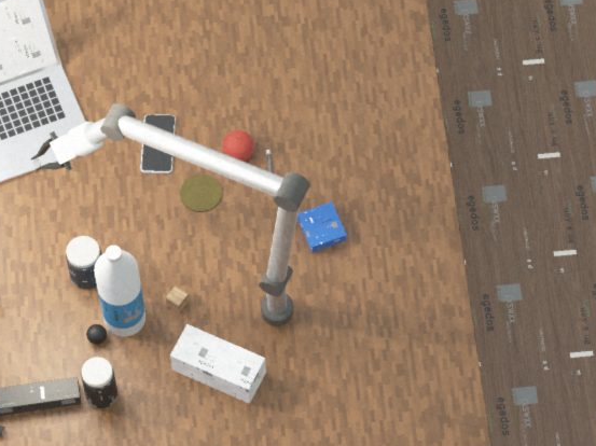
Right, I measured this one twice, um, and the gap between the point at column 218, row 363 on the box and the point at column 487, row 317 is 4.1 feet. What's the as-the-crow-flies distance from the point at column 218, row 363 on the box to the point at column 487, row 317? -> 4.1 feet
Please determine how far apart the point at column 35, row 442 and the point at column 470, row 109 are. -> 5.9 feet
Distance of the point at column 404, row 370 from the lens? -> 16.9 feet
